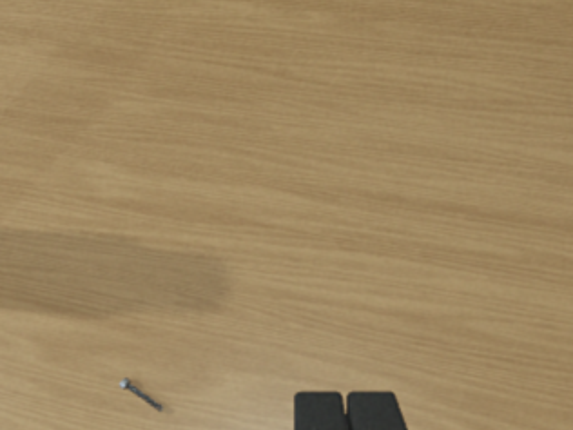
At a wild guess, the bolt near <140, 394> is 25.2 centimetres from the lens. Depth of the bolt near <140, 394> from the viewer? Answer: 31.4 centimetres
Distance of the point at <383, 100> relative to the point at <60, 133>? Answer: 18.9 centimetres
